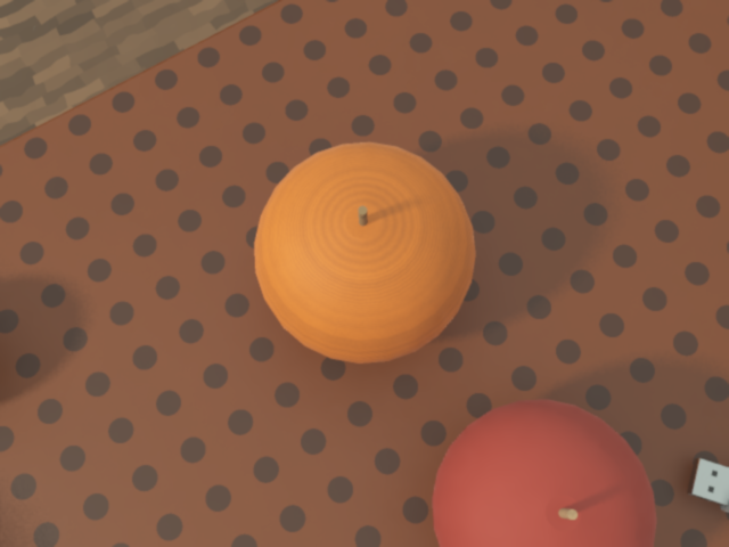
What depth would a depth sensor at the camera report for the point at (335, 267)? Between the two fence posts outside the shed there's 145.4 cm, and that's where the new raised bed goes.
22.7 cm.
